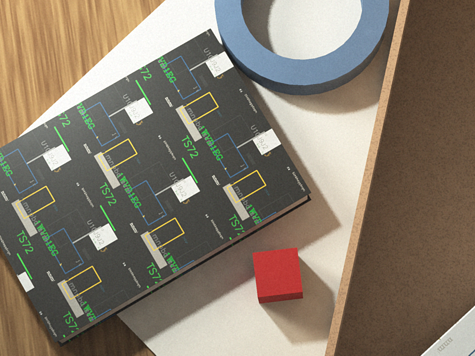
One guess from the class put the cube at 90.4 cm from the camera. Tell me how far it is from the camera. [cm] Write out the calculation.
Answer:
True size ≈ 2.7 cm
Opposite edges: (255, 278), (300, 272)
Apparent size = sqrt((300 - 255)^2 + (278 - 272)^2) = 45 px
Focal length ≈ 1650 px
Distance from the camera = focal length * true size / apparent size = 1650 * 2.7 / 45 = 99.0 cm
